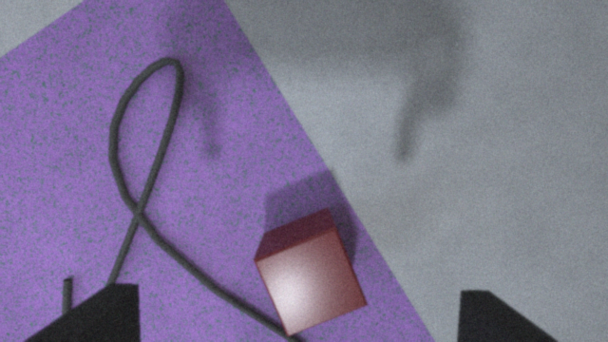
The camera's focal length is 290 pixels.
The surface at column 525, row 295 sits 17.8 centimetres from the camera.
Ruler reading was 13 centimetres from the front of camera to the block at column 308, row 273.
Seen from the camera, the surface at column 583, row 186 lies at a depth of 16.9 centimetres.
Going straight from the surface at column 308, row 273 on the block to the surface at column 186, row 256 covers 8.2 centimetres.
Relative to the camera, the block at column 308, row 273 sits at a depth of 13 centimetres.
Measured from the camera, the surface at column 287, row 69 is 16 centimetres away.
